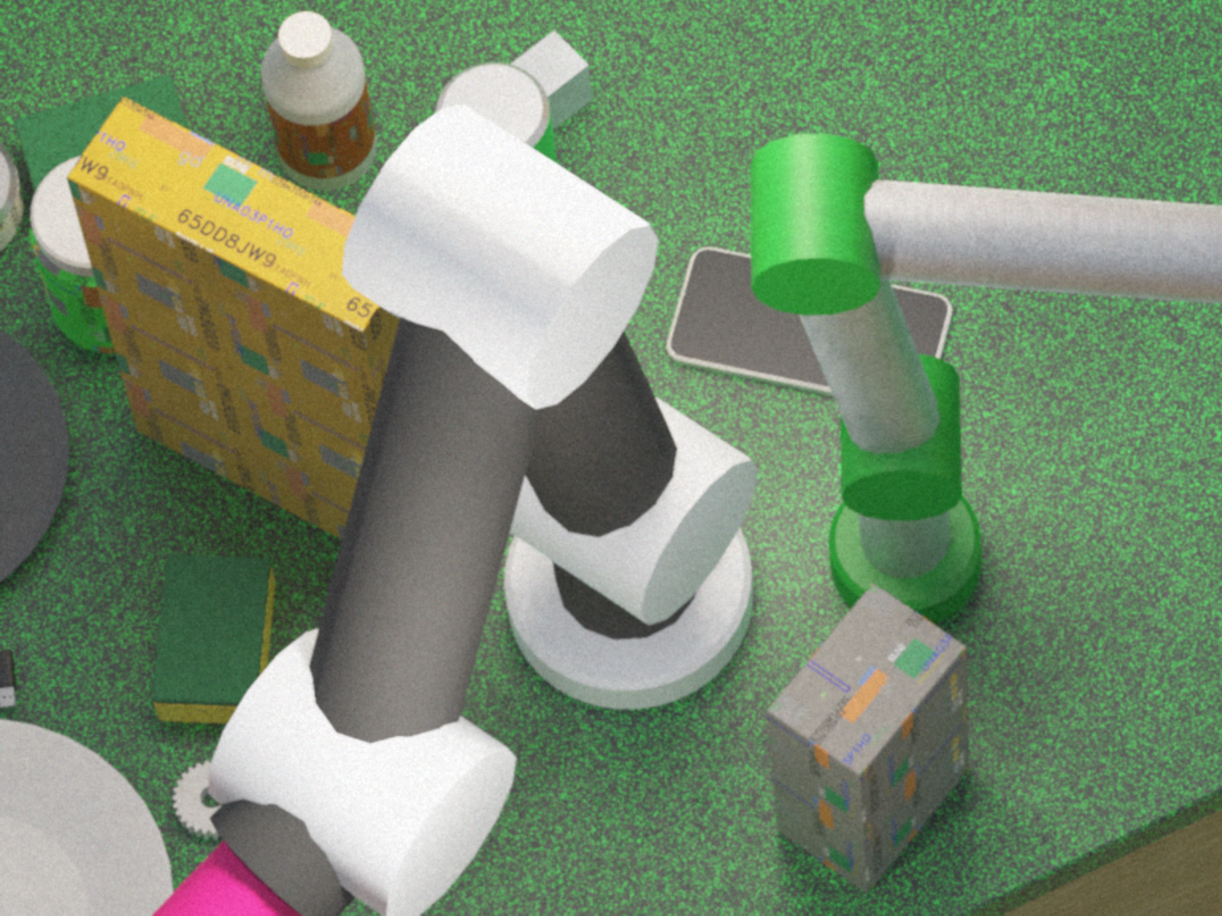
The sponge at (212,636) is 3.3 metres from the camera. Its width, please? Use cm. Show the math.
Depth = 330.0 cm (your figure)
Edges: (159, 633), (267, 644)
Size in the image = √((267 - 159)² + (644 - 633)²) = 109 px
Focal length ≈ 6630 px
Real size = depth × size in the image / focal length = 330.0 × 109 / 6630 = 5.4 cm
